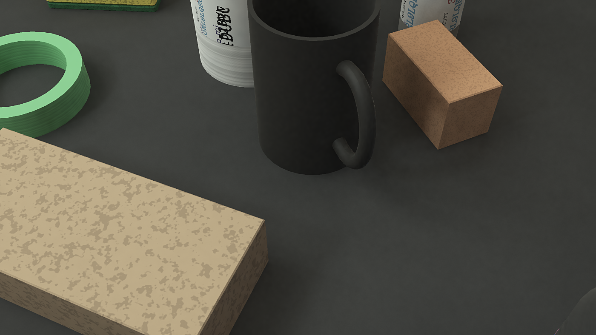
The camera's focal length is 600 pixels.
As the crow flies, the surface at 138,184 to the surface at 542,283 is 24.6 centimetres.
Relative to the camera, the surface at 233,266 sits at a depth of 31.8 centimetres.
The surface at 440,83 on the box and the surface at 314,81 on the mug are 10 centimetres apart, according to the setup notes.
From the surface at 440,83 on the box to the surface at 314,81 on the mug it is 10 centimetres.
